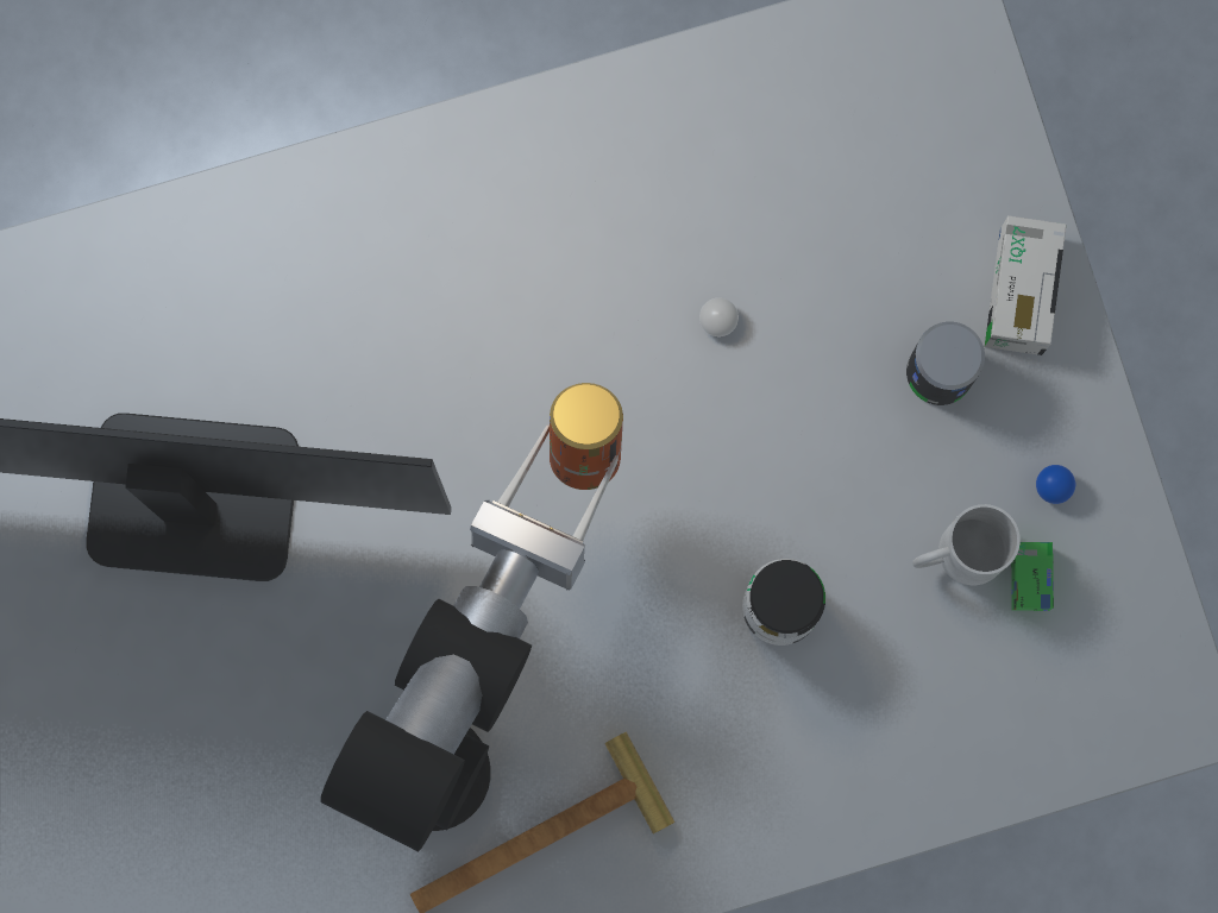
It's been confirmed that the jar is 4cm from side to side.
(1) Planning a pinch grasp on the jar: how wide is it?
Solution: 4cm
